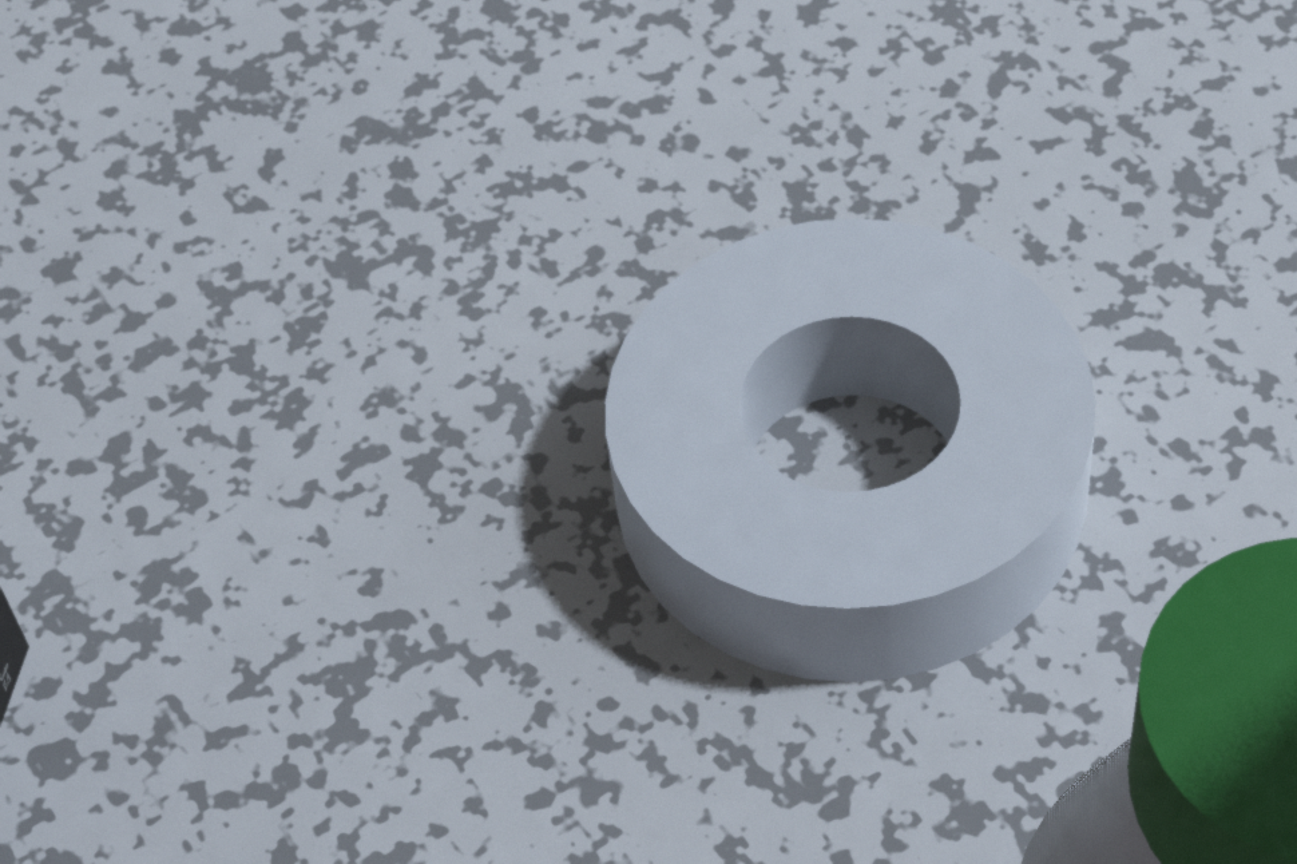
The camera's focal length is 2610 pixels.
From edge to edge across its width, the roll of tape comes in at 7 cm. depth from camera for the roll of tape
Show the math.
Real size ~ 7.0 cm, as given
Edge pixels: (609, 450), (1091, 450)
Size in the image = 1091 - 609 = 482 px
Distance = focal length * real size / size in the image = 2610 * 7.0 / 482 = 37.9 cm
